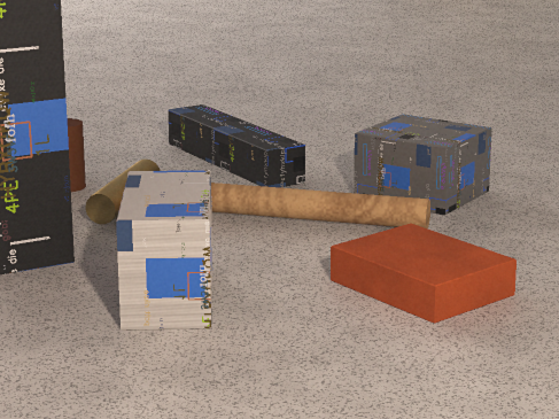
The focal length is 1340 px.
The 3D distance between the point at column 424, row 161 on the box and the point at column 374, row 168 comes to 0.05 meters.
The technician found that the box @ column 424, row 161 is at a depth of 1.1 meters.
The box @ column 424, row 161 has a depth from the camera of 1.1 meters.
